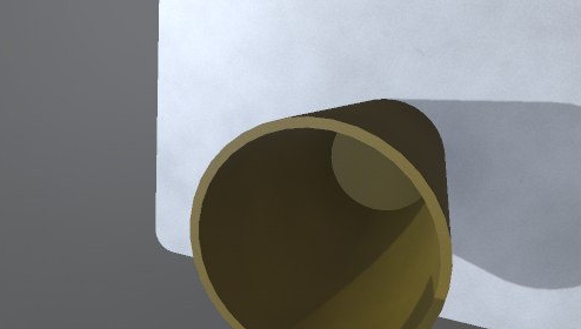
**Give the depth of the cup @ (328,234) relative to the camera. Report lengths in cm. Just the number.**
24

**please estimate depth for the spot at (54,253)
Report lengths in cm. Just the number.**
35

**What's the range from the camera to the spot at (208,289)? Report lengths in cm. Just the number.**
18

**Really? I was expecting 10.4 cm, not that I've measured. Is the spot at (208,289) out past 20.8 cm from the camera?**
No

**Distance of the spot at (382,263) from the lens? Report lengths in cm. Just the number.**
22.1

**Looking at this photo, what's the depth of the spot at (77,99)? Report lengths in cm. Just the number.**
31.6

